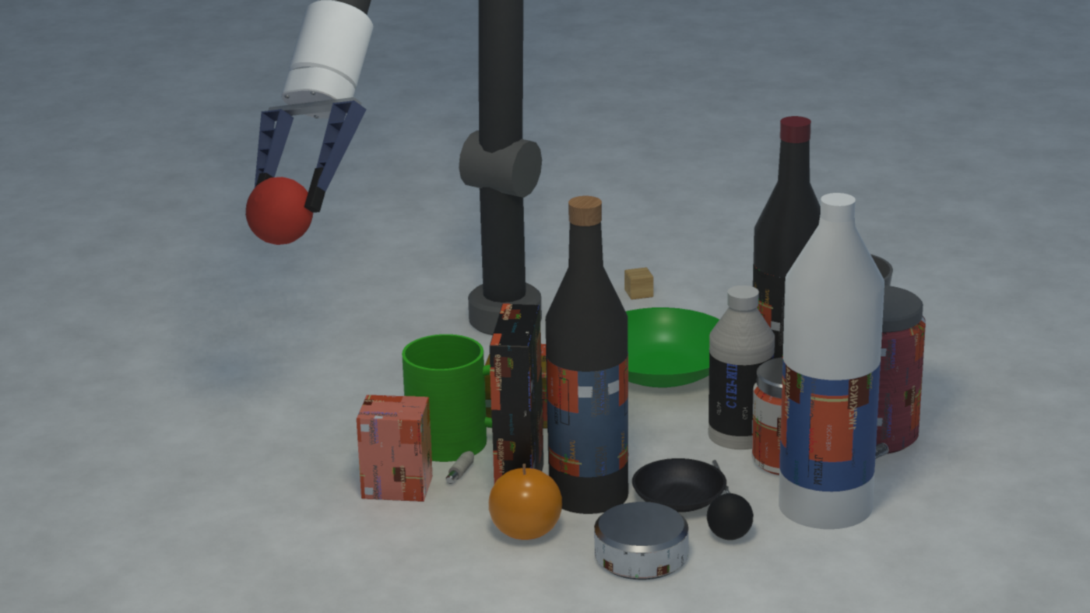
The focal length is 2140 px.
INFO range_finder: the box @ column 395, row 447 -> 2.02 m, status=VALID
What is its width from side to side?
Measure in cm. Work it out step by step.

Depth ≈ 202.0 cm (as stated)
Edges: (358, 449), (430, 446)
Size in the image = sqrt((430 - 358)^2 + (449 - 446)^2) = 72 px
True size = depth * size in the image / focal length = 202.0 * 72 / 2140 = 6.8 cm
